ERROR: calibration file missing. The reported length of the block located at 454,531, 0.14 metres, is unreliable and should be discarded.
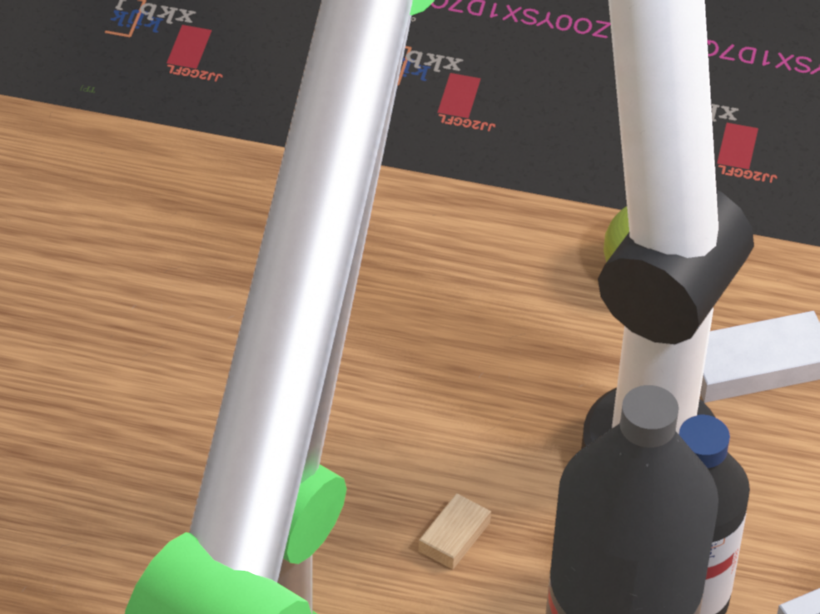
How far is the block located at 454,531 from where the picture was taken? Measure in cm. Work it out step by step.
Real size ≈ 4.7 cm
Opposite edges: (432, 558), (476, 503)
Apparent size = √((476 − 432)² + (558 − 503)²) = 70 px
Focal length ≈ 3000 px
Distance from the camera = focal length × real size / apparent size = 3000 × 4.7 / 70 = 201.4 cm
